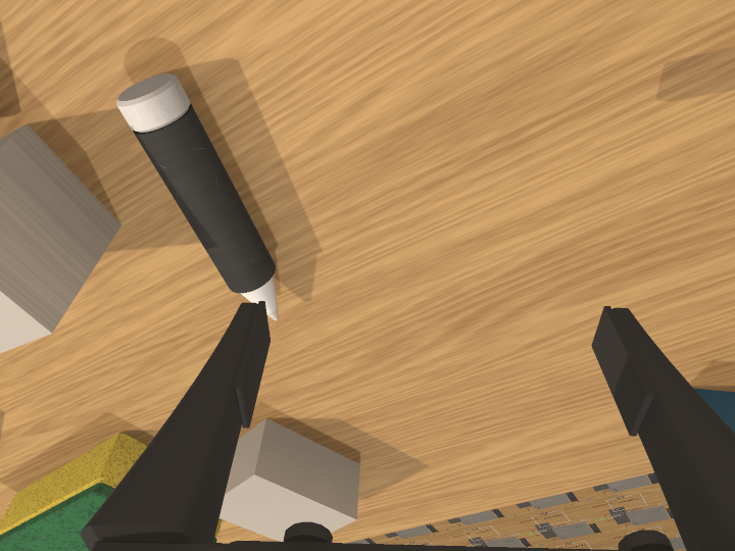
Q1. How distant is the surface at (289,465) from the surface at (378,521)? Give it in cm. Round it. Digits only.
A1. 10

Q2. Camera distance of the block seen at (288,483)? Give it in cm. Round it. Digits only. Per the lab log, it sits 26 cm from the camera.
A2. 26

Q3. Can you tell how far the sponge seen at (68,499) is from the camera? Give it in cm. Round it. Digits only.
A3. 27

